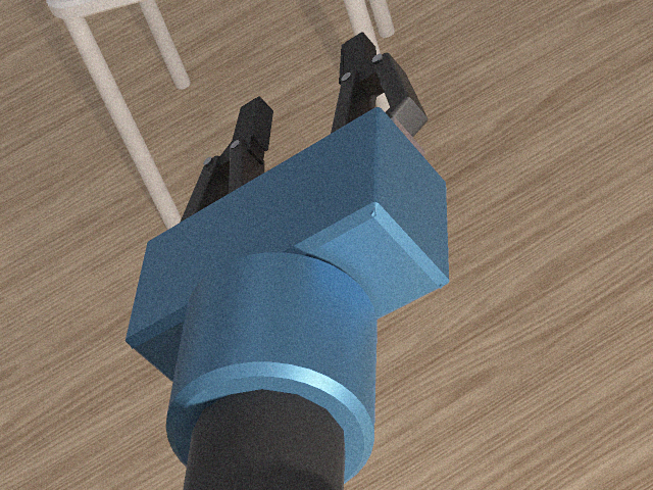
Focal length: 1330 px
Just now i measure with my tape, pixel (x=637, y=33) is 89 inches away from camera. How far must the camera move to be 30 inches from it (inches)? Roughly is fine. 59
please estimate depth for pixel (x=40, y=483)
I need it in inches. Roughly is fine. 76
